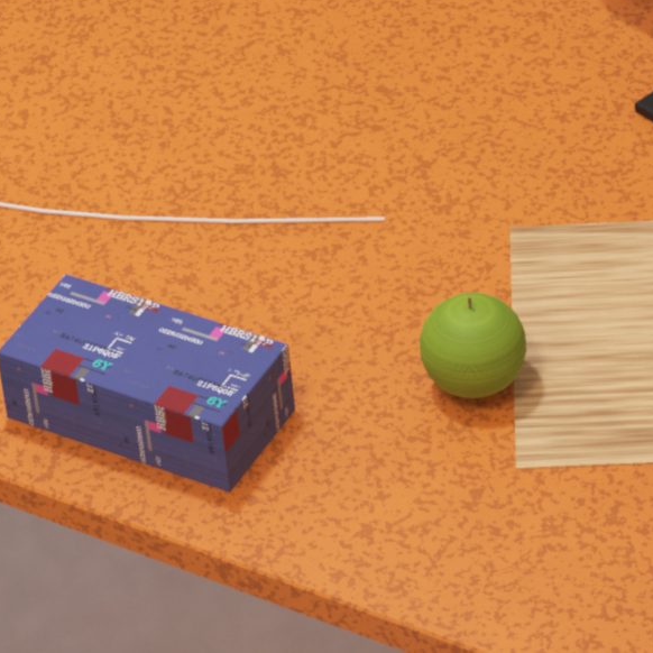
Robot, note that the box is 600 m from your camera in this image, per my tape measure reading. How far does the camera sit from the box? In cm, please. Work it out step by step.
600 m can't be right, so I'll go by the picture.
Physical size ≈ 20.3 cm
Edge pixels: (11, 336), (282, 426)
Size in the image = √((282 - 11)² + (426 - 336)²) = 286 px
Focal length ≈ 4140 px
Depth = focal length · physical size / size in the image = 4140 · 20.3 / 286 = 293.9 cm
